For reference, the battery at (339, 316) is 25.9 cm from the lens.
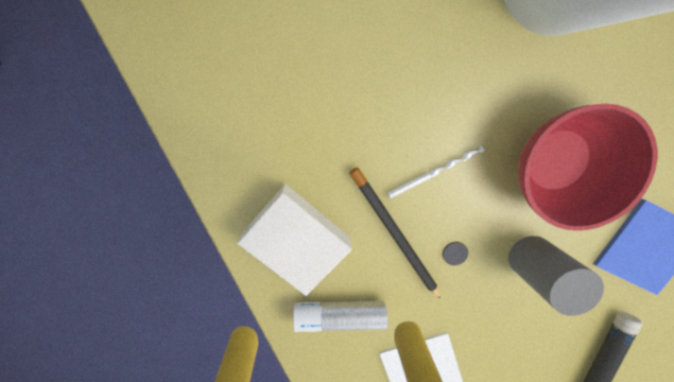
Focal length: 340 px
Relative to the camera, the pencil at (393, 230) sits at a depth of 25.4 cm.
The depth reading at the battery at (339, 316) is 25.9 cm.
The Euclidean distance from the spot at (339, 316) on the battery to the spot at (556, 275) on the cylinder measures 14.5 cm.
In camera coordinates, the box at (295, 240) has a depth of 23.6 cm.
